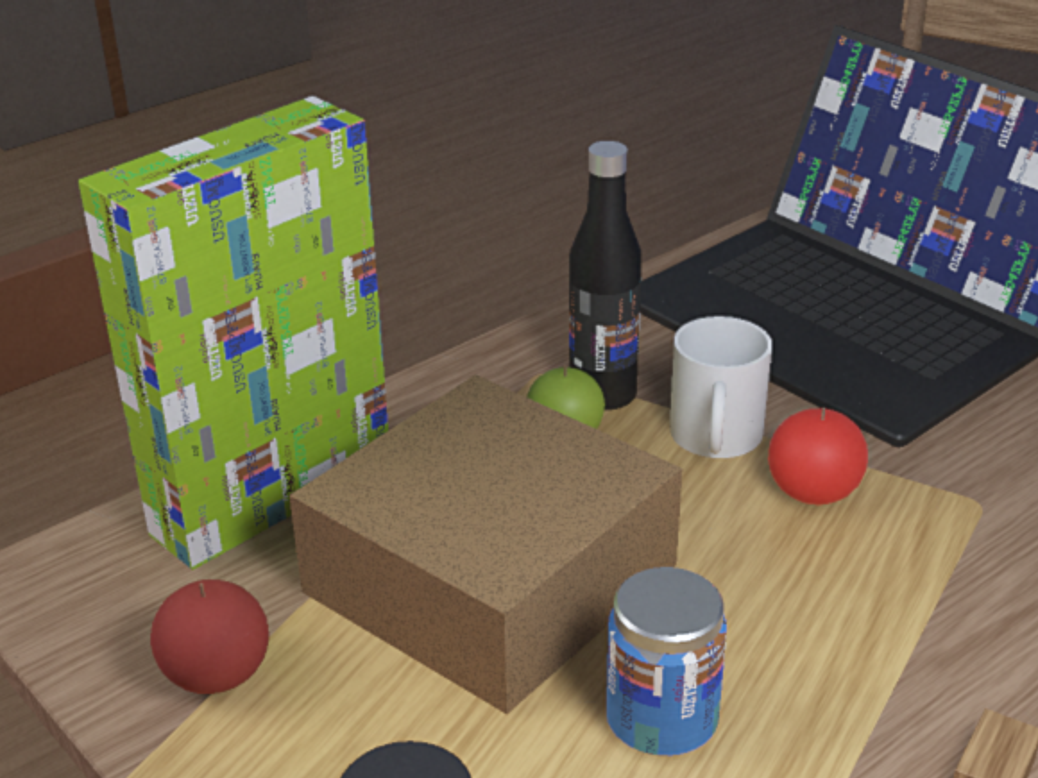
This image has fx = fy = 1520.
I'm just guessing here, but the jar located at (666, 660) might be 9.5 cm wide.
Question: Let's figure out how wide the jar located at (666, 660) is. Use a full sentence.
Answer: The true width of the jar located at (666, 660) is 7.2 cm.

